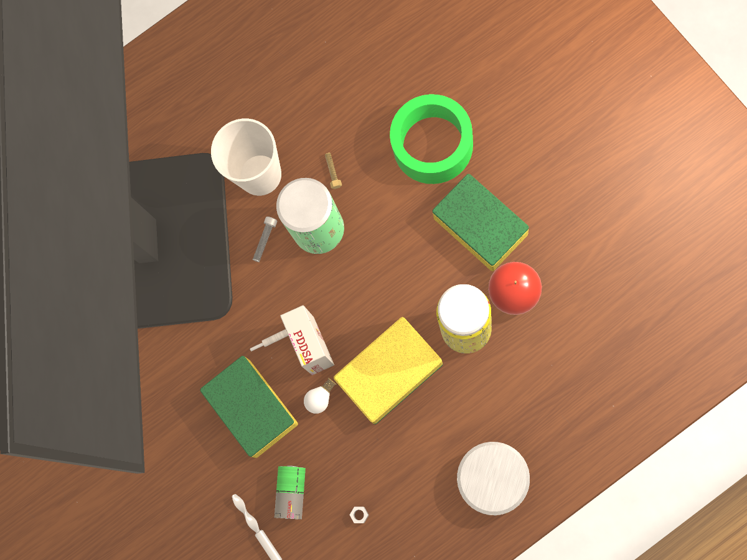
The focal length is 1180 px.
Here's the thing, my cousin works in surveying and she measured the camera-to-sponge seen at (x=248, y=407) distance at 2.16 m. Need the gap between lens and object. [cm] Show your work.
Distance from the camera = 216.0 cm, as given
So the depth is 216.0 cm.
